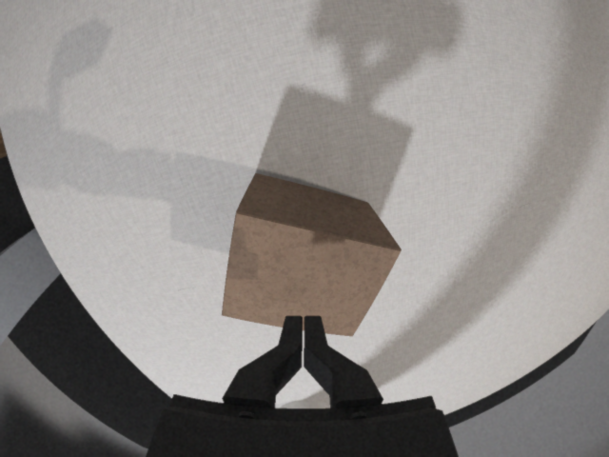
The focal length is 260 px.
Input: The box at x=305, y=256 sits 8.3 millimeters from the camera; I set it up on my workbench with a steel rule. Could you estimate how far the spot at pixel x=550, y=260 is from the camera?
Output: 258 millimeters.
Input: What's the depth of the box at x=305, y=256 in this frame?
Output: About 136 millimeters, going by the photo. Is 8.3 millimeters a typo?
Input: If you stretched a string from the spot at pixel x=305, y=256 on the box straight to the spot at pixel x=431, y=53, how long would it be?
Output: 180 millimeters.
